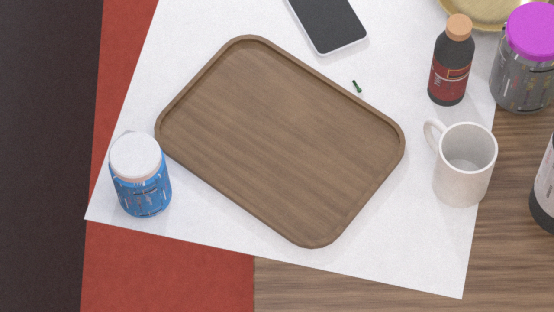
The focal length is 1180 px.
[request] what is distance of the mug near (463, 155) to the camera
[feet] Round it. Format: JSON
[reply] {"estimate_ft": 5}
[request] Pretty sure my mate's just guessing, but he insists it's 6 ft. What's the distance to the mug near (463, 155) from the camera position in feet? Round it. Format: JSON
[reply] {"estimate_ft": 5}
